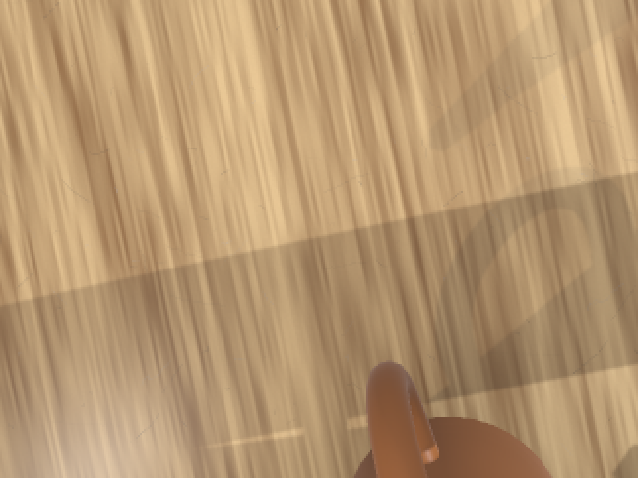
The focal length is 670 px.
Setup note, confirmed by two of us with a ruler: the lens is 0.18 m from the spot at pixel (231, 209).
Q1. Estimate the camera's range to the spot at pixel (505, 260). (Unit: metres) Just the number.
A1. 0.175

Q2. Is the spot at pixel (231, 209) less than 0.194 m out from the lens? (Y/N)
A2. Y

